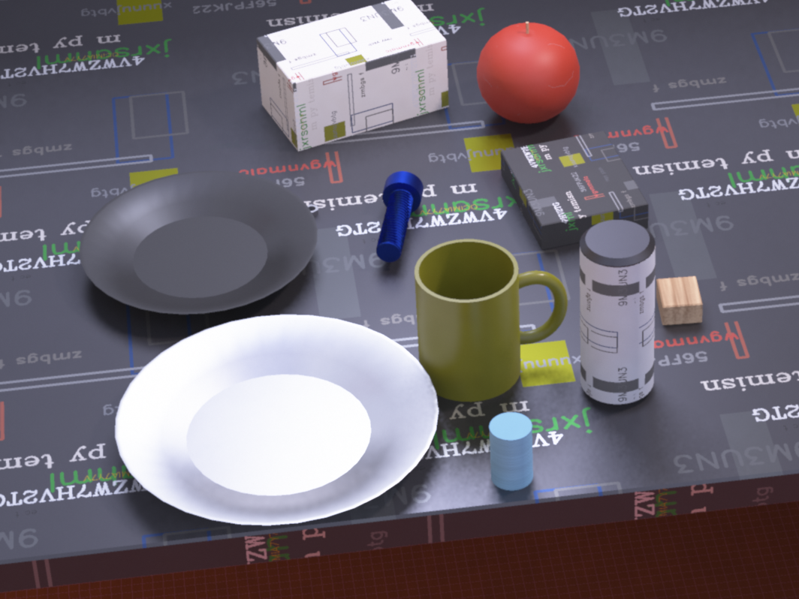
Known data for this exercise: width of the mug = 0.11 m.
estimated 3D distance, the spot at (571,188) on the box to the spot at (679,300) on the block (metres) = 0.15
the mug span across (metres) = 0.11
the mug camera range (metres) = 2
